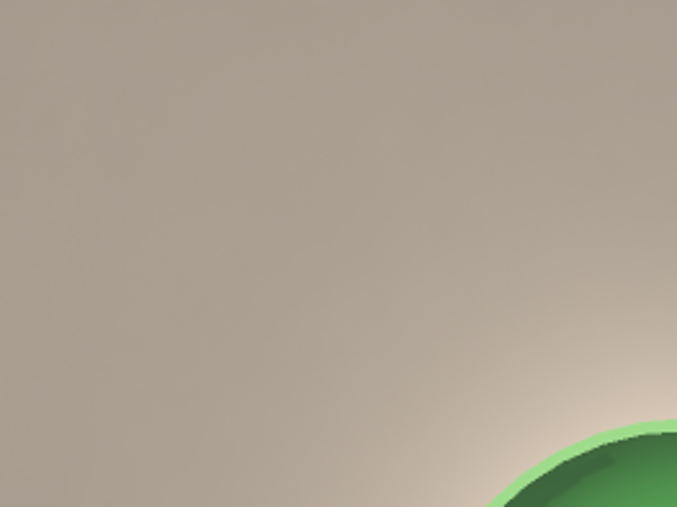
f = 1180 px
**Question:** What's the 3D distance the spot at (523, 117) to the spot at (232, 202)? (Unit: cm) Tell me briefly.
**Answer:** 10.9 cm or so.

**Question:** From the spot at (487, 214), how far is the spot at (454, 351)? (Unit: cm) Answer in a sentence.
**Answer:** I'd say 4.6 cm.

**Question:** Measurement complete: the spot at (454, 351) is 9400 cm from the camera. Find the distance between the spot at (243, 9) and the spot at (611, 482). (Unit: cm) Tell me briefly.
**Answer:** Straight line: 26.8 cm.

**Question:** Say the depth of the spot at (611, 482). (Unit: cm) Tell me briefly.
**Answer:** Roughly 27.3 cm.

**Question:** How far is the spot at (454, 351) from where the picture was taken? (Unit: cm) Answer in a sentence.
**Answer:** 9400 cm can't be right. It looks like about 34.6 cm.

